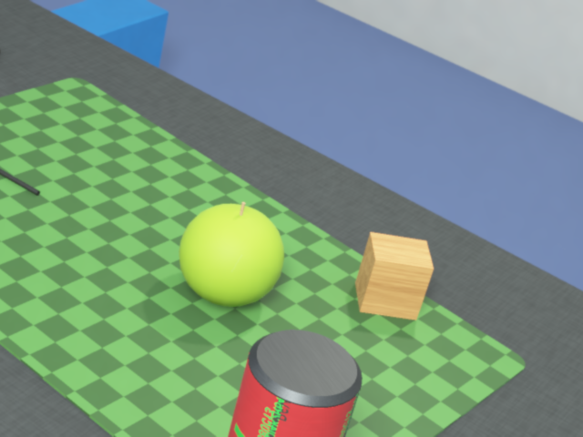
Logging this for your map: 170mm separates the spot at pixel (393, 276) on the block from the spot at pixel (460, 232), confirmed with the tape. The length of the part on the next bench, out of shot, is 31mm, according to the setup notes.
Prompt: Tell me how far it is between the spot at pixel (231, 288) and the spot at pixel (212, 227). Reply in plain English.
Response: I get 45mm.

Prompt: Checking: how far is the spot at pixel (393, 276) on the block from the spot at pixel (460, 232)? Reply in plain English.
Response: 170mm, as you mentioned.

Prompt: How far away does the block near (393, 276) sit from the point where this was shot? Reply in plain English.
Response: The camera is 945mm from the block near (393, 276).

